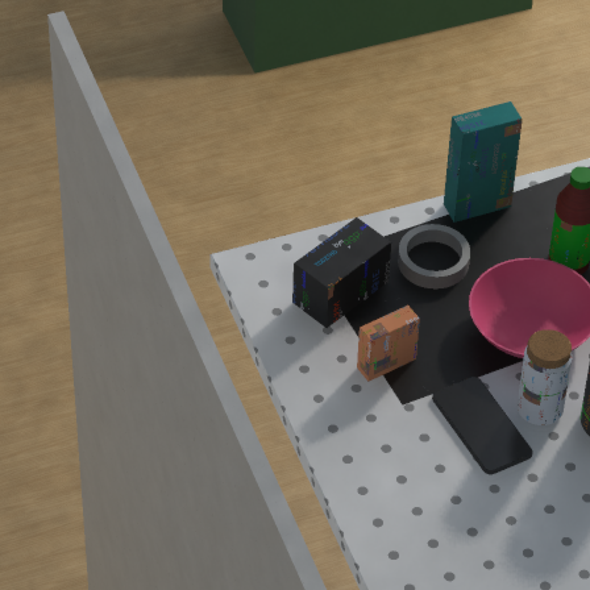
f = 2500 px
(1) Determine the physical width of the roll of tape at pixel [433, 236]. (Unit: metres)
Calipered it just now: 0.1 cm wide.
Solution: 0.1 cm can't be right. It looks like about 0.1 m.
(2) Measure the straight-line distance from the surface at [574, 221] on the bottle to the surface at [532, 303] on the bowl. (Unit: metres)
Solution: 0.13 m
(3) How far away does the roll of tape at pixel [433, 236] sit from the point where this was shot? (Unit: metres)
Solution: 3.42 m
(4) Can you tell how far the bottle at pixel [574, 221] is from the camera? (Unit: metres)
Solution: 3.31 m
